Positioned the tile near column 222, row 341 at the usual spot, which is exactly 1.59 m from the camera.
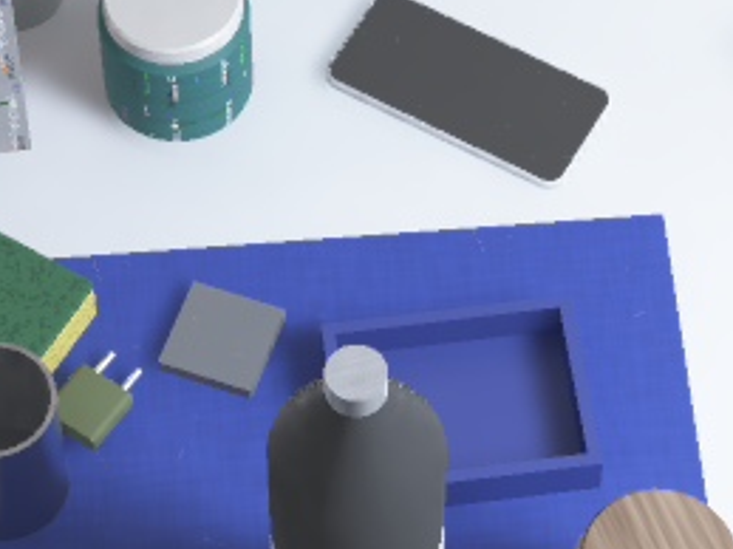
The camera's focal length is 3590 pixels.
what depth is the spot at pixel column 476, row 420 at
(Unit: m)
About 1.58 m

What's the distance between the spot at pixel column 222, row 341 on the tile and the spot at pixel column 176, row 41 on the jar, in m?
About 0.13 m

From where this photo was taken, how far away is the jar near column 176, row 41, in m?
About 1.59 m

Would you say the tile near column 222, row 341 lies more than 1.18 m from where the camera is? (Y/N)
Y

